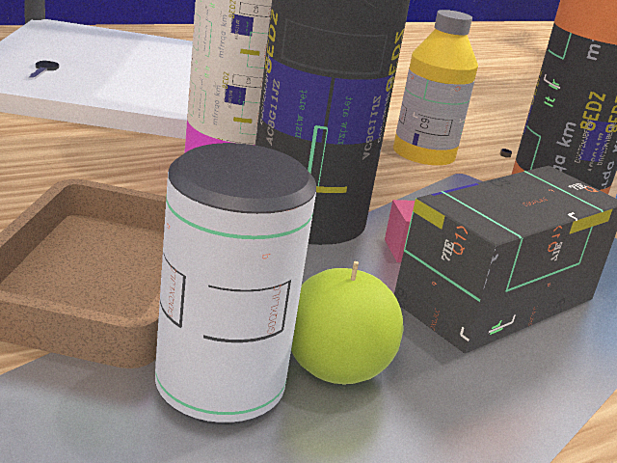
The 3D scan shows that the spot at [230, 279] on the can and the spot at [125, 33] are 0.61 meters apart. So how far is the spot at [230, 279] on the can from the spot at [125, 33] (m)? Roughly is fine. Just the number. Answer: 0.61
